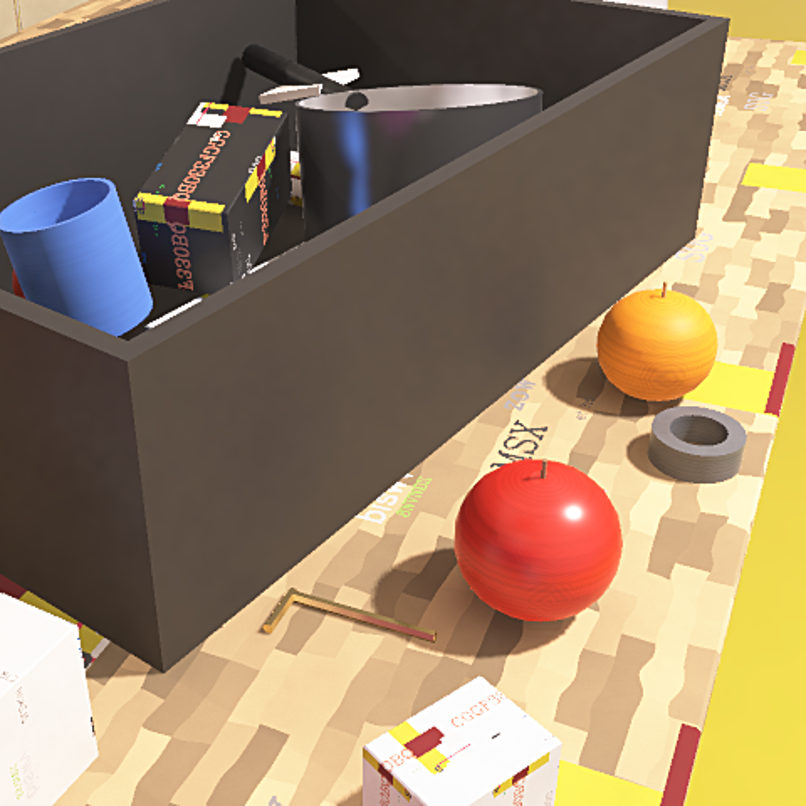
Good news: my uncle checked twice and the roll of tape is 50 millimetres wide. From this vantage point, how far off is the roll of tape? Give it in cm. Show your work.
Actual size = 5.0 cm (as stated)
Edges: (651, 436), (743, 454)
Apparent size = √((743 - 651)² + (454 - 436)²) = 94 px
Focal length ≈ 1210 px
Distance = focal length · actual size / apparent size = 1210 · 5.0 / 94 = 64.4 cm
